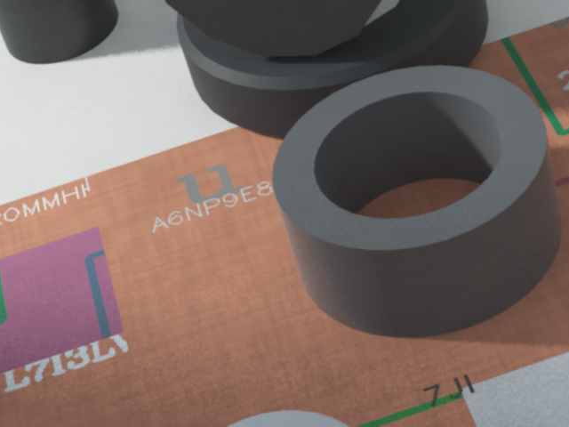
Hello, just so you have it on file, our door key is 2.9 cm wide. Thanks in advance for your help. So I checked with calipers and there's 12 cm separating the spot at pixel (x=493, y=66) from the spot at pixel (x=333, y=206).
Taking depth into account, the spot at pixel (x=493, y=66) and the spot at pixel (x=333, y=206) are 12 cm apart.
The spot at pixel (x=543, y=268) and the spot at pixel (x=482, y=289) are 2.6 cm apart.
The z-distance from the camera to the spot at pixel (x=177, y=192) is 61.1 cm.
